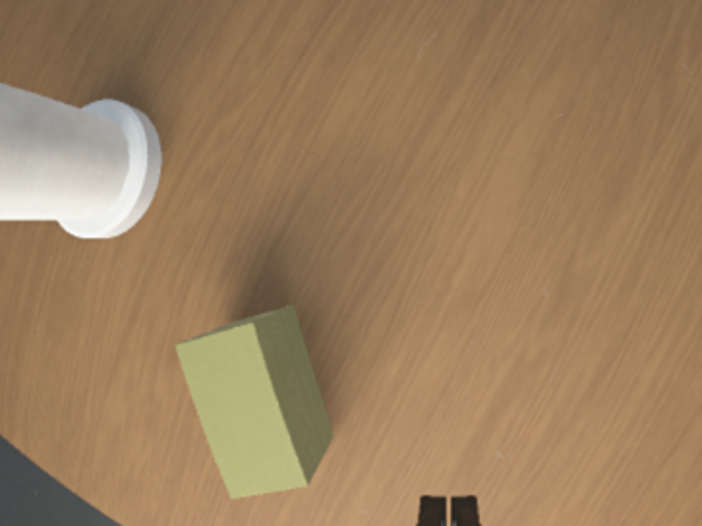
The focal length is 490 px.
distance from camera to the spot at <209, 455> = 30.5 cm
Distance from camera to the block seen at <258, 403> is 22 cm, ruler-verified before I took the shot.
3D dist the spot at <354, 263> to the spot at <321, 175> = 5.4 cm
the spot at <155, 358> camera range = 30.1 cm
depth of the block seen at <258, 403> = 22 cm
